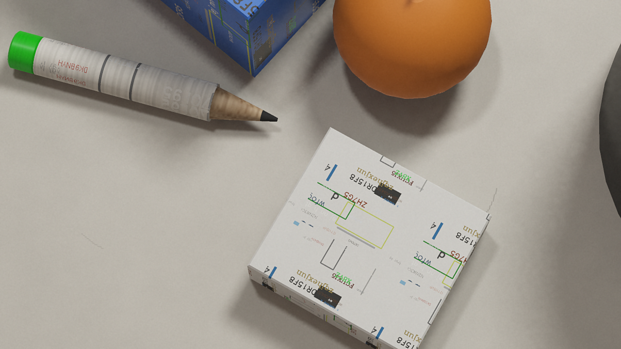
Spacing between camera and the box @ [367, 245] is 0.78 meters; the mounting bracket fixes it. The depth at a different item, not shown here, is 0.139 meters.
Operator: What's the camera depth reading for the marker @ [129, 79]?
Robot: 0.816 meters
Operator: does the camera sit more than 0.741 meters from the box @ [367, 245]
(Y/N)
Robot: Y
